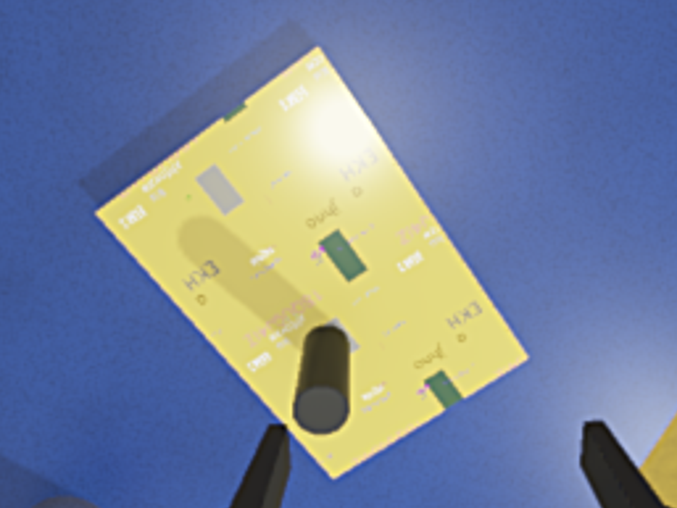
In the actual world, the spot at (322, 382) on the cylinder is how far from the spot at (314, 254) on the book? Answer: roughly 0.071 m
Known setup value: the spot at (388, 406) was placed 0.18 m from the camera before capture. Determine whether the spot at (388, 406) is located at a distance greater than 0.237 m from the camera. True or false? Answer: False
